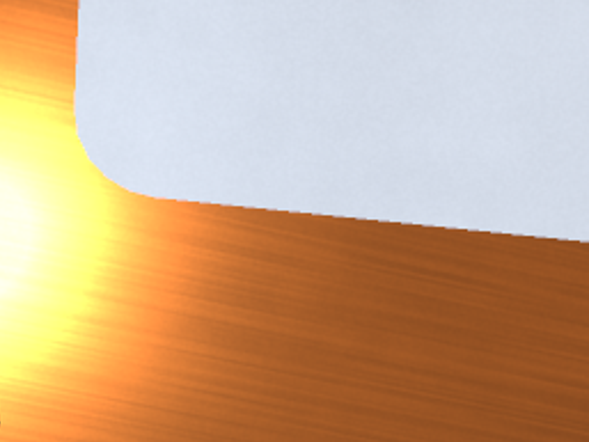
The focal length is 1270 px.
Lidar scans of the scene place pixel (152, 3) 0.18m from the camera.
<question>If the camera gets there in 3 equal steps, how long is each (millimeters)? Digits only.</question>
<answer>60</answer>
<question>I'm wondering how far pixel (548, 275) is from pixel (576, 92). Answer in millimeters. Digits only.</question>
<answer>29</answer>
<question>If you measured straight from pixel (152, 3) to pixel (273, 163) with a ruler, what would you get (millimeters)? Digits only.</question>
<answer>29</answer>
